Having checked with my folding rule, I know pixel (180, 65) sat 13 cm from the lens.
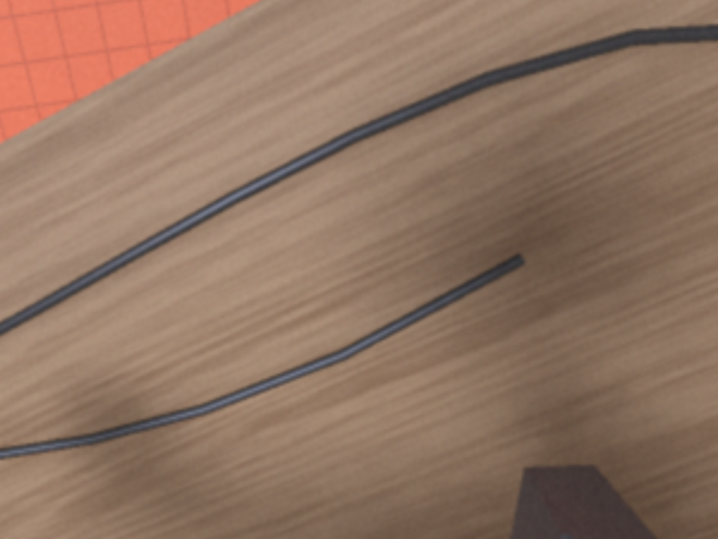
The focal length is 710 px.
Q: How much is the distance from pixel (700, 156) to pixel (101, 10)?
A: 11.5 cm
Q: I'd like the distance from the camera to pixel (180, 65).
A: 13 cm
